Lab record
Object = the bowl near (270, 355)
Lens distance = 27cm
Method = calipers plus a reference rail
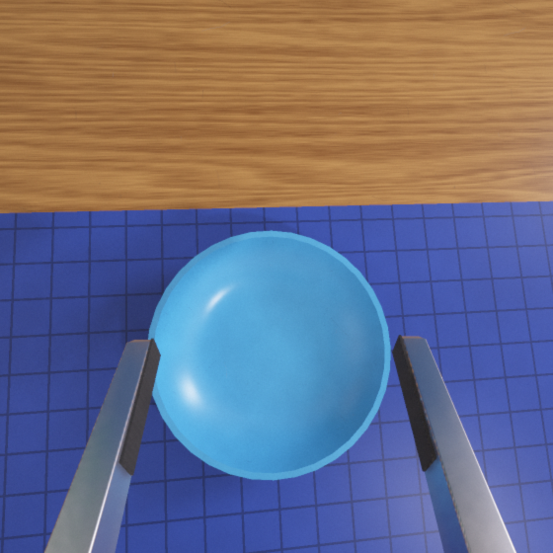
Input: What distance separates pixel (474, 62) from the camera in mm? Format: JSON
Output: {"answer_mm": 329}
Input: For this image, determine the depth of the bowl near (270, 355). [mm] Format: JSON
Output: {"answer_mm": 270}
